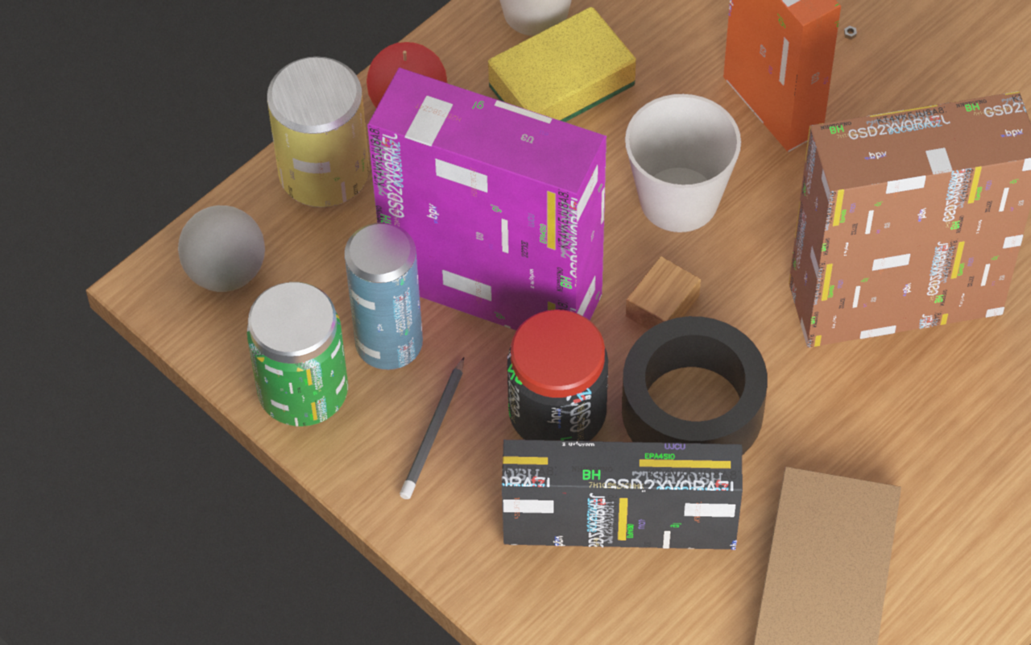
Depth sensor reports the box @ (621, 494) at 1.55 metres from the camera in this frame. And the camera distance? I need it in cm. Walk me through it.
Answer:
Depth = 155.0 cm (as stated)
There's nothing to calculate: the depth is 155.0 cm.
